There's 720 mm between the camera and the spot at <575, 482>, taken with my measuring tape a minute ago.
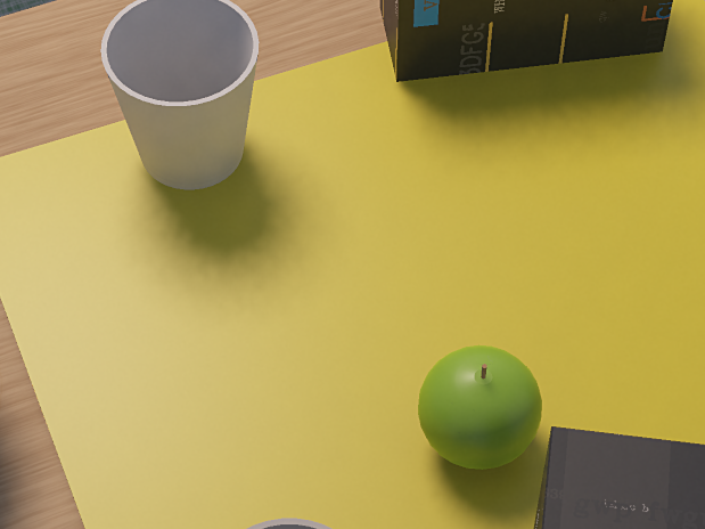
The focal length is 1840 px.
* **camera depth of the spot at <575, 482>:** 720 mm
